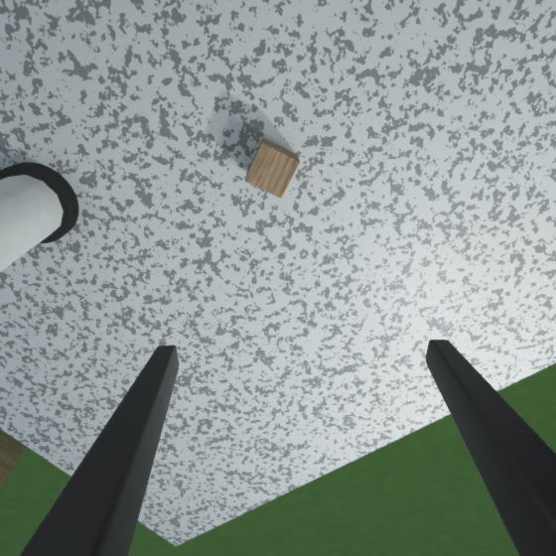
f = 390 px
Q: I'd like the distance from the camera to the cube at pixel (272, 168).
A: 15.8in.
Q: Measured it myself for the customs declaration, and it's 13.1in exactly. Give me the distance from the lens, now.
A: 13.1in.
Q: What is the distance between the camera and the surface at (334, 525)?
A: 72.6in.
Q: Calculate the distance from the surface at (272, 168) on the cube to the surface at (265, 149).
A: 0.6in.
